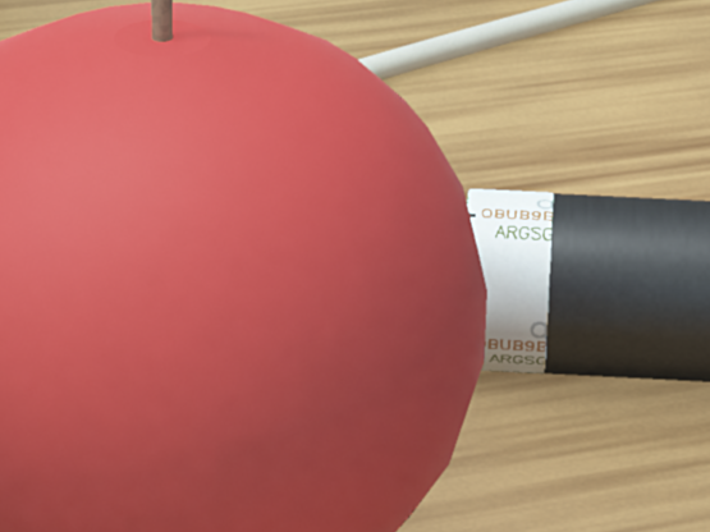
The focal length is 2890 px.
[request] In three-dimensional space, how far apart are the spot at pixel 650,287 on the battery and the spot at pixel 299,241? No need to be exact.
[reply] 9cm.
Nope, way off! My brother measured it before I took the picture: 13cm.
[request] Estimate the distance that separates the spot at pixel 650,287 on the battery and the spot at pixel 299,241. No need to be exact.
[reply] 13cm.
